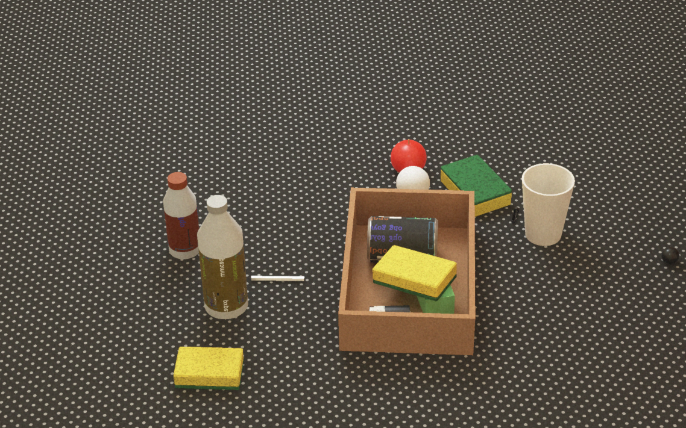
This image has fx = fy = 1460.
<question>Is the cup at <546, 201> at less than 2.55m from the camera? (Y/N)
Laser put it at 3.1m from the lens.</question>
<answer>N</answer>
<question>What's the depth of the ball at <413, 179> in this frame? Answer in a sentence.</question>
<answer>The ball at <413, 179> has a depth from the camera of 3.28m.</answer>
